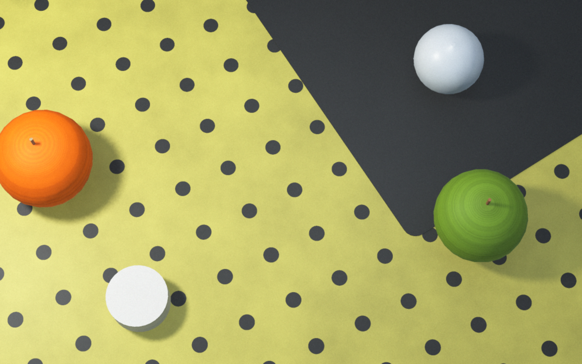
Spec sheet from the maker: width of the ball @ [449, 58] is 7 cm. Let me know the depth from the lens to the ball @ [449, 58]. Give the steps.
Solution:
Actual size: about 7.0 cm (from the question)
Opposite edges: (413, 59), (484, 59)
Size in pixels = 484 - 413 = 71 px
Focal length: about 1170 px
Depth = focal length * actual size / size in pixels = 1170 * 7.0 / 71 = 115.4 cm
